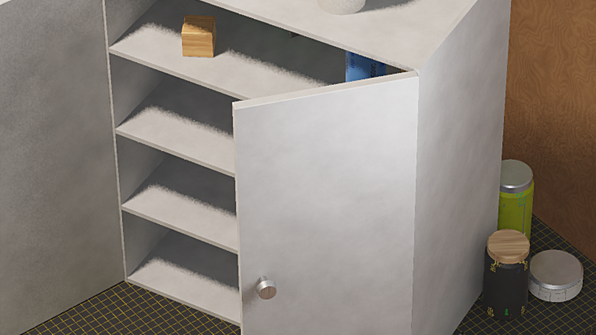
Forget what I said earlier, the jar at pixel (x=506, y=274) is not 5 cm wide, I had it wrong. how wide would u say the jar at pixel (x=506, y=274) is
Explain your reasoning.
Depth ≈ 322.3 cm
Endpoints: (483, 273), (528, 275)
Apparent span = √((528 - 483)² + (275 - 273)²) = 45 px
Focal length ≈ 2220 px
Actual span = depth × apparent span / focal length = 322.3 × 45 / 2220 = 6.5 cm
